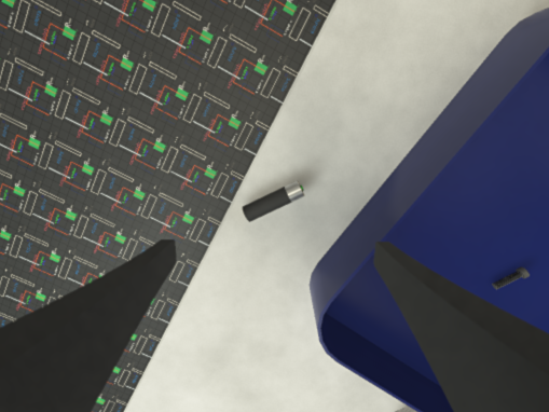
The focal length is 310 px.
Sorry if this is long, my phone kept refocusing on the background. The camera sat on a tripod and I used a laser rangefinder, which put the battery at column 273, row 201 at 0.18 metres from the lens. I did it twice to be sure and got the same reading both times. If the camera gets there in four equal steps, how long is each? 0.045 metres
